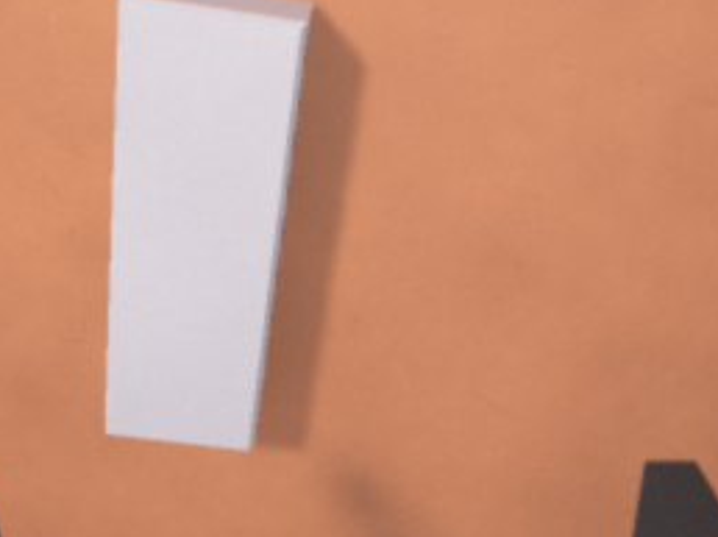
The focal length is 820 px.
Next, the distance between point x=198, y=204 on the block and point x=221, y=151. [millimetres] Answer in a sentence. The direct distance between point x=198, y=204 on the block and point x=221, y=151 works out to 15mm.
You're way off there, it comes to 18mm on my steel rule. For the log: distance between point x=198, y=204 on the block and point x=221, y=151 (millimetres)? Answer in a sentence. Between point x=198, y=204 on the block and point x=221, y=151, the distance is 18mm.
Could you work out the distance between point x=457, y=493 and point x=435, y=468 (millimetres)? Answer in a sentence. The distance from point x=457, y=493 to point x=435, y=468 is 16mm.
